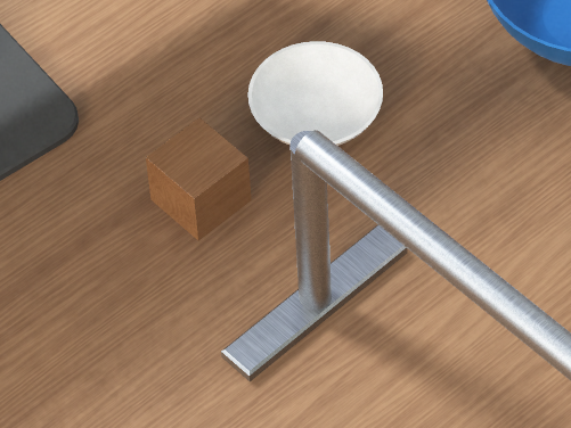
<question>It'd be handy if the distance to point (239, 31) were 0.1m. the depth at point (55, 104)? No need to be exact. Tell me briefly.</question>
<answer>Close to 2.1m.</answer>
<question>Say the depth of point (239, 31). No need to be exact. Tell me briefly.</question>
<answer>Close to 2.2m.</answer>
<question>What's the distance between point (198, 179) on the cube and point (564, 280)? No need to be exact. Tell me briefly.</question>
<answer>It's about 0.3m.</answer>
